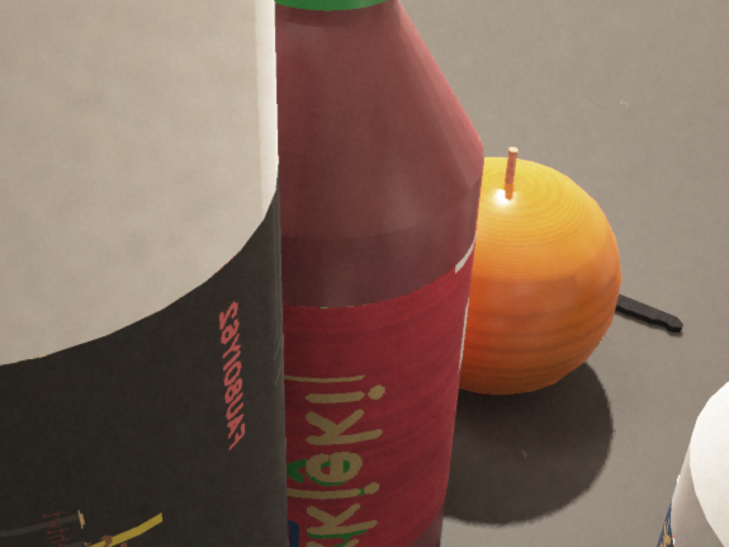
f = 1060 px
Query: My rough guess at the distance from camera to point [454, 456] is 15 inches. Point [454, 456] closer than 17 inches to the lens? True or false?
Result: true
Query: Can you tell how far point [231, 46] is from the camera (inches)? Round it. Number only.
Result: 4
